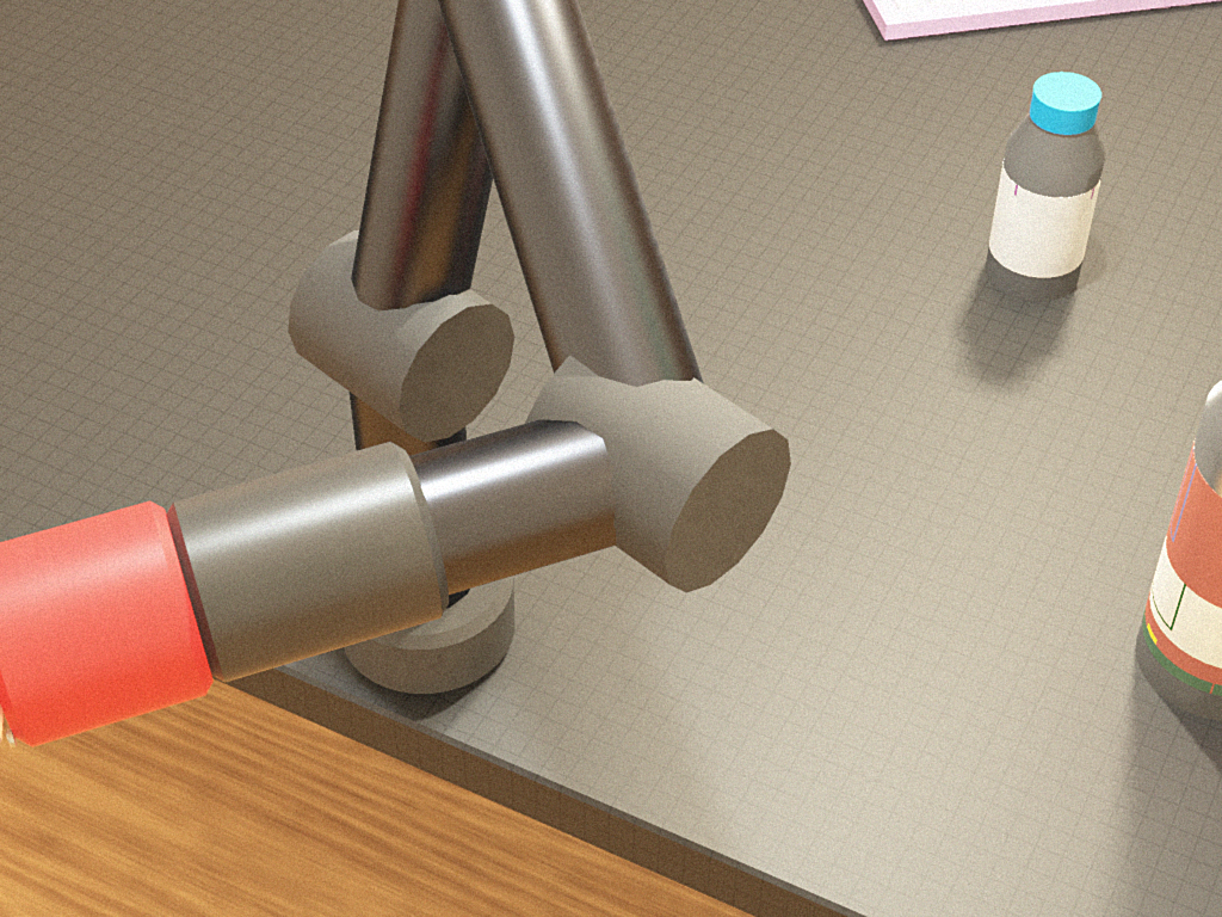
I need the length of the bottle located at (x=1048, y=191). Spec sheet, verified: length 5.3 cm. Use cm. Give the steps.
Physical span = 5.3 cm (as stated)
No estimate is needed, so the answer is 5.3 cm.
